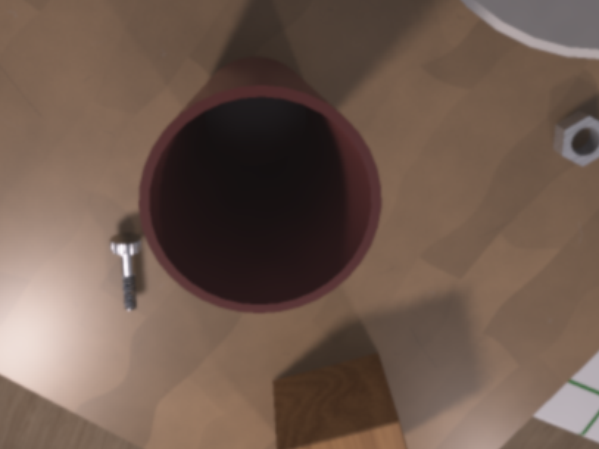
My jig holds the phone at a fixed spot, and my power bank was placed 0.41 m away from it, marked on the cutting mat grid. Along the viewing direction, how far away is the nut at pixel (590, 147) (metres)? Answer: ~0.32 m
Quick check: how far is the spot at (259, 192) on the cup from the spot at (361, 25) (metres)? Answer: ~0.081 m
